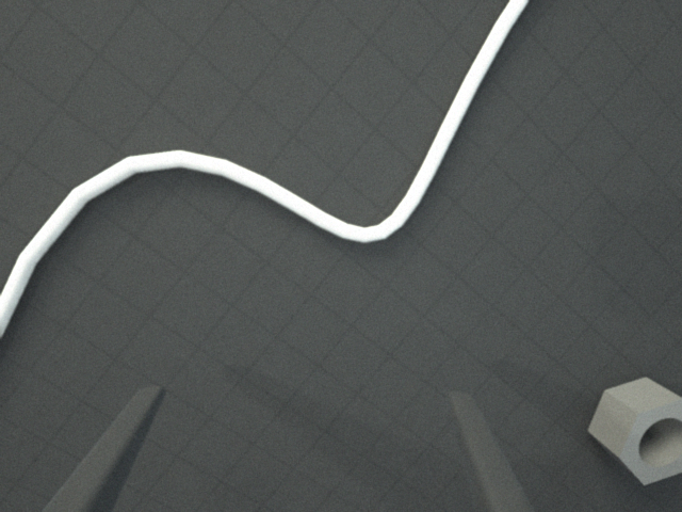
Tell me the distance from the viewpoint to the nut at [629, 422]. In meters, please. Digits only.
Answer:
0.16
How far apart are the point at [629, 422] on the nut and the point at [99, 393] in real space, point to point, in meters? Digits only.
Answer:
0.189
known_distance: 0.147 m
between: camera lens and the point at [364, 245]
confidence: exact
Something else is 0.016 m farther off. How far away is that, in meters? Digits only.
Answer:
0.163
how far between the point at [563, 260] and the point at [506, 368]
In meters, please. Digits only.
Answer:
0.046
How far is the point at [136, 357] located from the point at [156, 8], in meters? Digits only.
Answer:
0.107
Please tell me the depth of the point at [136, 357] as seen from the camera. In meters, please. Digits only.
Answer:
0.143
